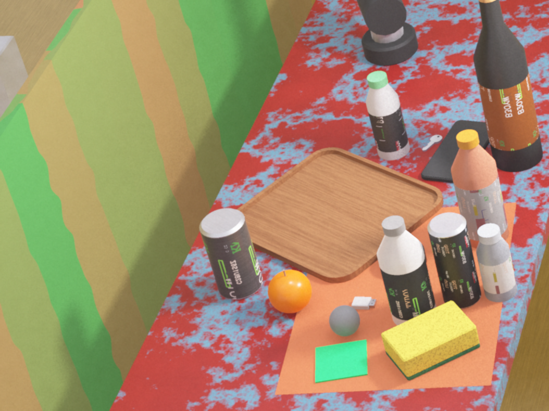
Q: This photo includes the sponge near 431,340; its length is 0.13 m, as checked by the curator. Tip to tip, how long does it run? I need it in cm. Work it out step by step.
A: Actual size: about 13.0 cm (from the question)
Answer: 13.0 cm
